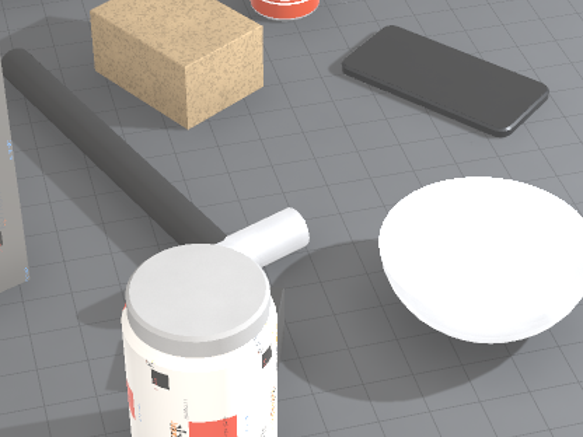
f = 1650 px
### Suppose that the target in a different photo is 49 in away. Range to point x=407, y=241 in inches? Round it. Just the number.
40

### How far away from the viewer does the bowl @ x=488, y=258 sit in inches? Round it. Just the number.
41

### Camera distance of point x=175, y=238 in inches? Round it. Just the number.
41

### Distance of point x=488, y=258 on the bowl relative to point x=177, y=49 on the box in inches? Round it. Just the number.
10

